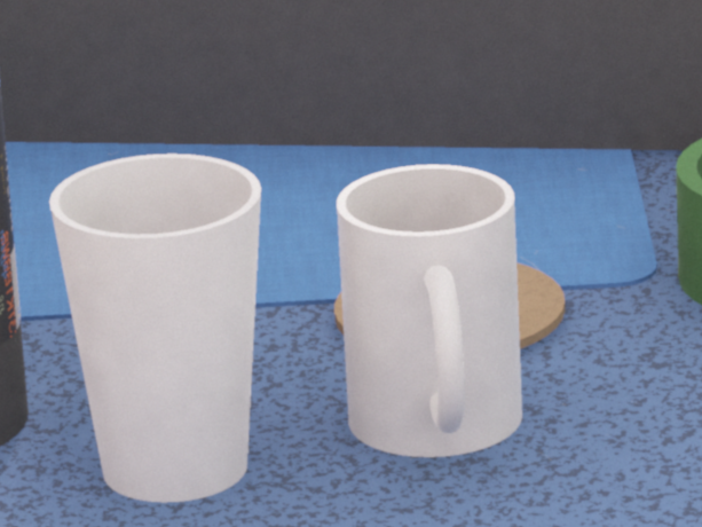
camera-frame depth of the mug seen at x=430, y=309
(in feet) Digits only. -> 5.2
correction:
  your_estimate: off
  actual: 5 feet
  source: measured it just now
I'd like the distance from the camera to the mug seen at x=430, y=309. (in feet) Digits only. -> 5
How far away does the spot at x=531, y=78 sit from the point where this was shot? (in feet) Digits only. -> 5.8
